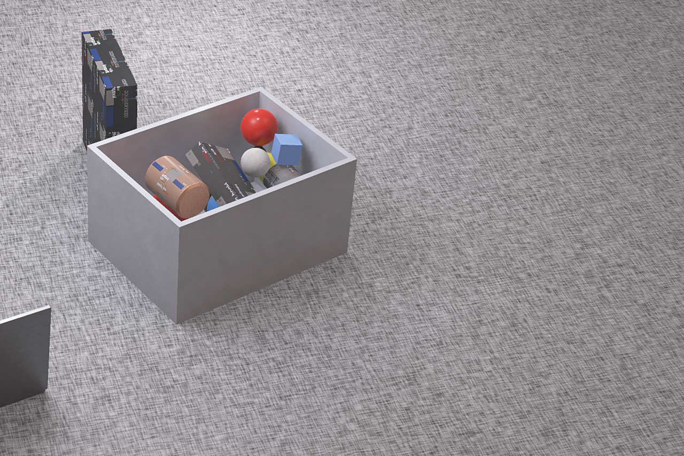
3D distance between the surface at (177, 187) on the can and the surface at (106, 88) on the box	1 ft
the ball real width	0.2 ft
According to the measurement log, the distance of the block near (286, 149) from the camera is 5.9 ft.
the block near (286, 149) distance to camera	5.9 ft
